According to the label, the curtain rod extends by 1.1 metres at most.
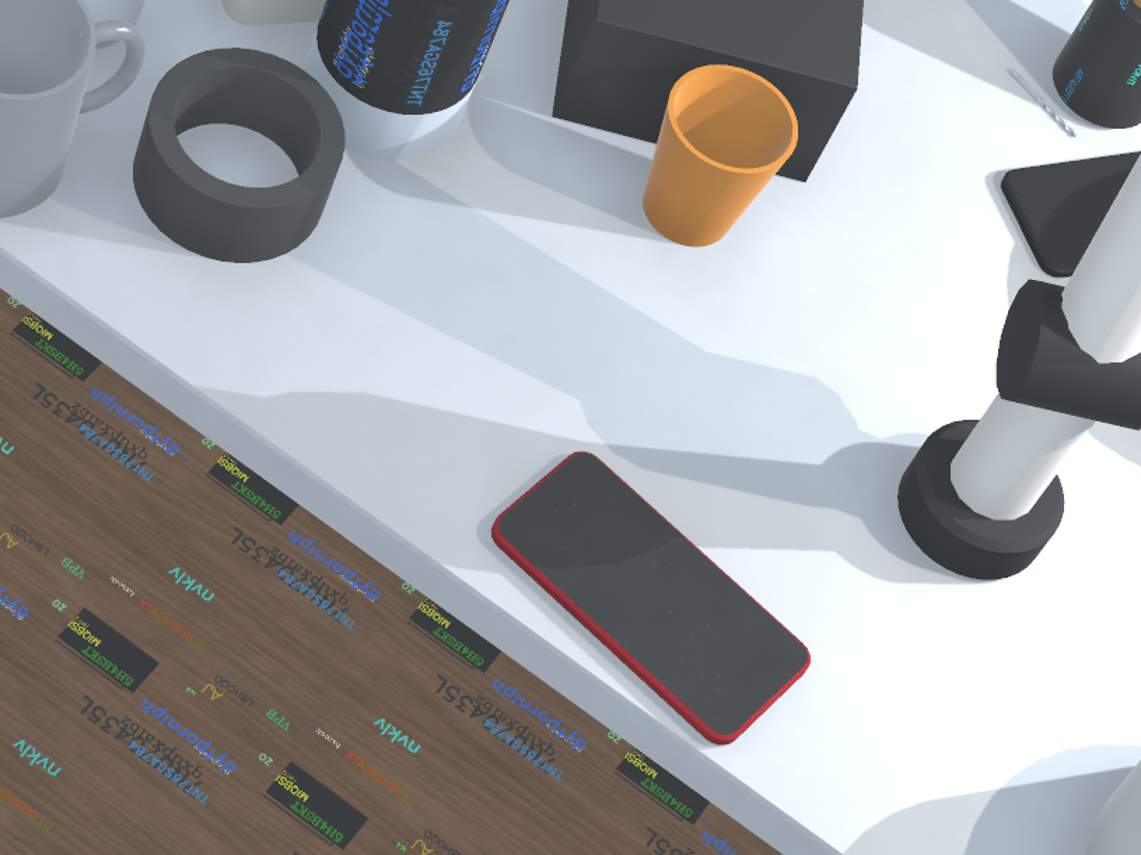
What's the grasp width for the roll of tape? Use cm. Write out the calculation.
Depth ≈ 171.7 cm
Edge pixels: (144, 124), (331, 186)
Span in pixels = √((331 - 144)² + (186 - 124)²) = 197 px
Focal length ≈ 3430 px
Actual span = depth · span in pixels / focal length = 171.7 · 197 / 3430 = 9.9 cm
